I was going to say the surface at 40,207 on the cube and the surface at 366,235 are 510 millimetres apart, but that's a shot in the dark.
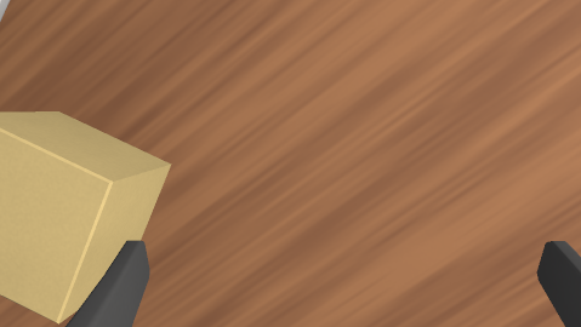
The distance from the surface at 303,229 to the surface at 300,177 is 13 millimetres.
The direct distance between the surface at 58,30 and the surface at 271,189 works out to 67 millimetres.
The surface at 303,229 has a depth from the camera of 124 millimetres.
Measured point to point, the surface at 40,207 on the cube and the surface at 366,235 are 73 millimetres apart.
